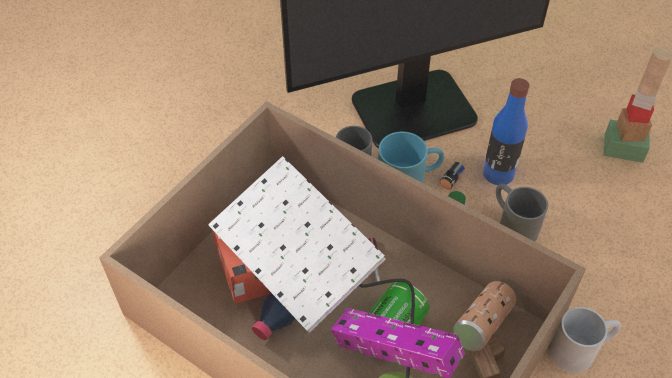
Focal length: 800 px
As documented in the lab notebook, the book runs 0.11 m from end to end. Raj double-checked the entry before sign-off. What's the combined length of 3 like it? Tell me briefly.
Going by the figure you gave, it's 0.33 m.
